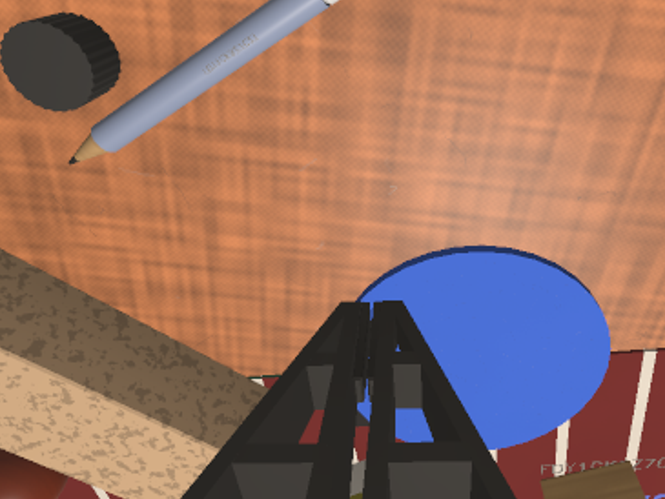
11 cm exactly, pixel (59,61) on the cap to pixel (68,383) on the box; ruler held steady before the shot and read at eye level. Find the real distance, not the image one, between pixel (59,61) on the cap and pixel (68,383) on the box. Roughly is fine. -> 11 cm.
